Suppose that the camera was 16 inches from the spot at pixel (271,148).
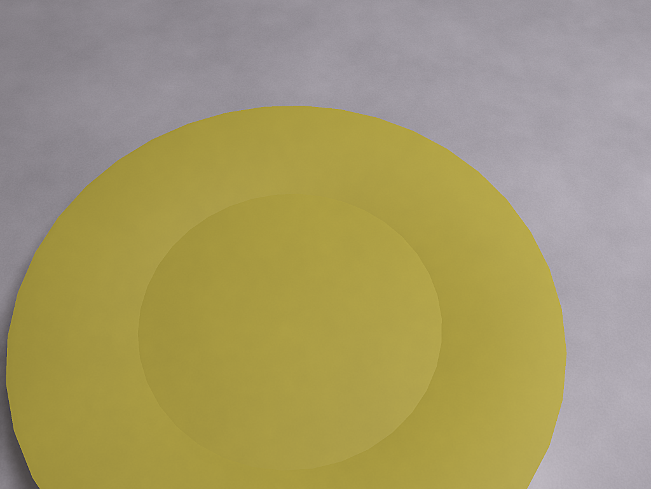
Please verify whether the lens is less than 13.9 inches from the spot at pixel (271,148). No.
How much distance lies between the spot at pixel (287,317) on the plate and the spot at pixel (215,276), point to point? 2 inches.
